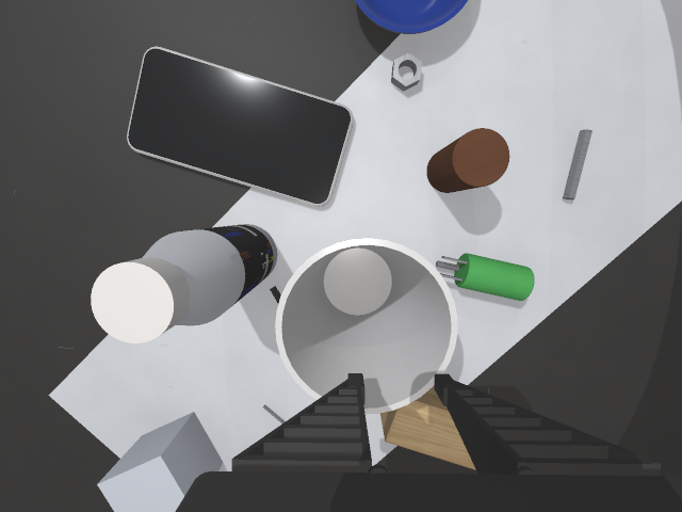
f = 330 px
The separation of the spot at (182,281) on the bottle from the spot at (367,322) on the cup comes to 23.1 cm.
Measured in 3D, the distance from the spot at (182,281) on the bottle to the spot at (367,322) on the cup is 23.1 cm.
